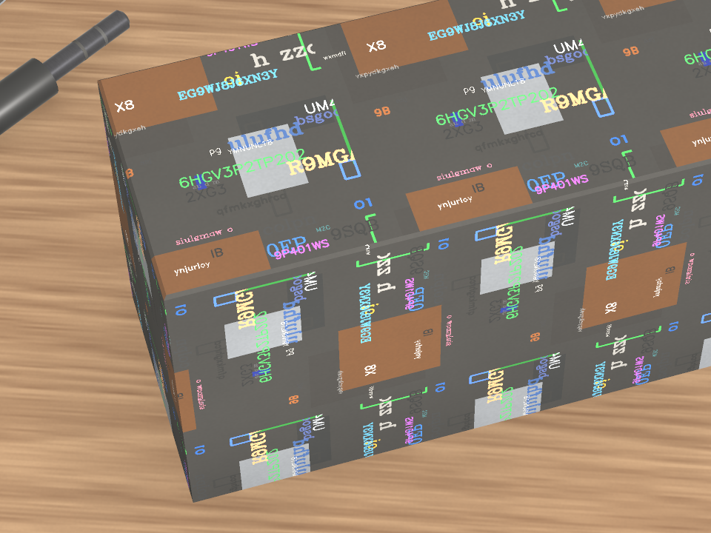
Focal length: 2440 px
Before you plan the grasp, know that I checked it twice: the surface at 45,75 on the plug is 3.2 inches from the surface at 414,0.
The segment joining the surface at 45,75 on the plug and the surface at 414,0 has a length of 3.2 inches.
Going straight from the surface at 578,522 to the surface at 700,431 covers 1.2 inches.
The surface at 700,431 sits 18.2 inches from the camera.
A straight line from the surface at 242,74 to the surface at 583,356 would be 3.3 inches long.
